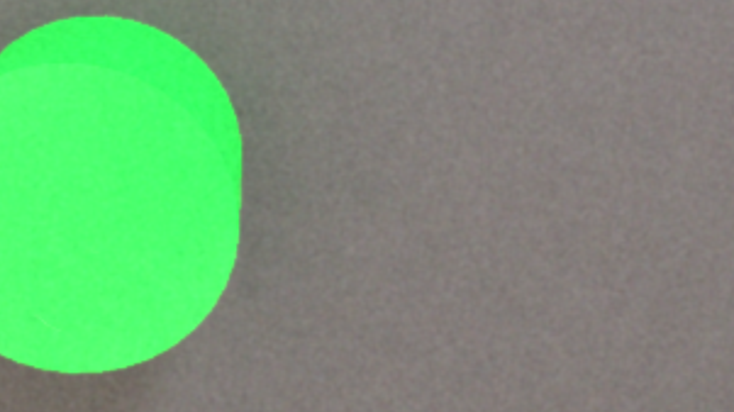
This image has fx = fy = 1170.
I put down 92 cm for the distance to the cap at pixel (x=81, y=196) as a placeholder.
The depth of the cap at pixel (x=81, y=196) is 14.9 cm.
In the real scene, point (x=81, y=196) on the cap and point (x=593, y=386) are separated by 9.6 cm, point to point.
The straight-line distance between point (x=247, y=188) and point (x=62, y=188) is 4 cm.
